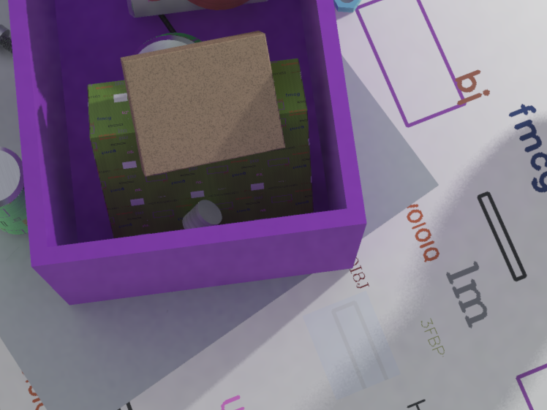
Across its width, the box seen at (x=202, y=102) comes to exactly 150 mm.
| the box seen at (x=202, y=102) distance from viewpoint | 1535 mm. |
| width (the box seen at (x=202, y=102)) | 150 mm. |
